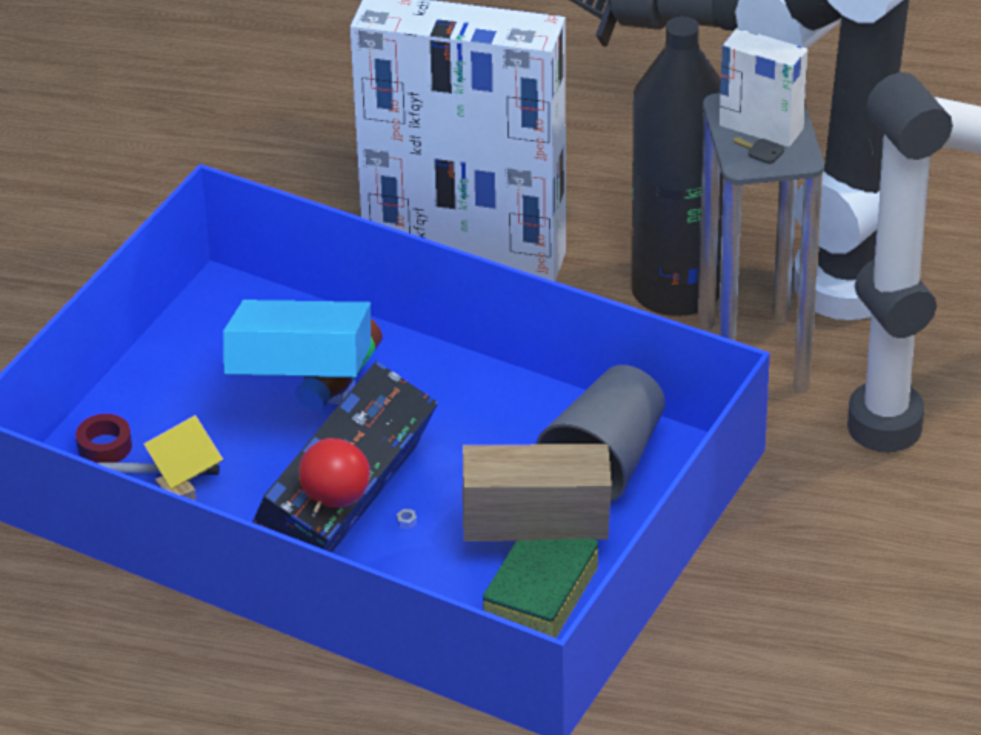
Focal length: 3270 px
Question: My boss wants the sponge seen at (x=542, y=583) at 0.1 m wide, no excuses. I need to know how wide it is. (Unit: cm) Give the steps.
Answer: Depth ≈ 283.3 cm
Opposite edges: (507, 556), (579, 598)
Size in the image = √((579 − 507)² + (598 − 556)²) = 83 px
Real size = depth × size in the image / focal length = 283.3 × 83 / 3270 = 7.2 cm
